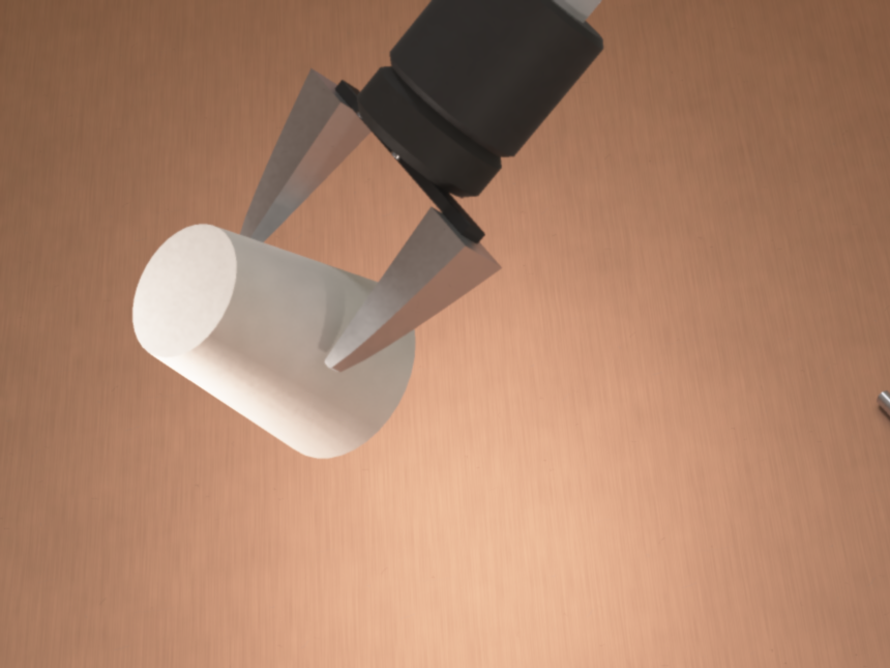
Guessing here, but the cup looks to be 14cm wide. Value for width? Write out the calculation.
Distance ≈ 99.0 cm
Edge pixels: (226, 404), (319, 262)
Size in the image = √((319 - 226)² + (404 - 262)²) = 170 px
Focal length ≈ 2230 px
True size = distance × size in the image / focal length = 99.0 × 170 / 2230 = 7.5 cm
